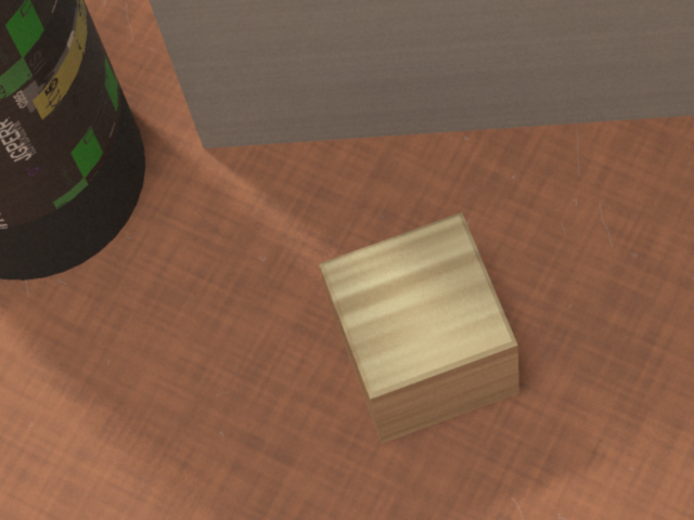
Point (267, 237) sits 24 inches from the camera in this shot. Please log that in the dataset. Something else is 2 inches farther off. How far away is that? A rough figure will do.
26 inches.
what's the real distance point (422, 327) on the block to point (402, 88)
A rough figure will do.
Roughly 3 inches.
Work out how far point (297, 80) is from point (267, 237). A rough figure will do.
Roughly 2 inches.
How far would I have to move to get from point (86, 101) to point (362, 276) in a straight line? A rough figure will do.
Roughly 4 inches.
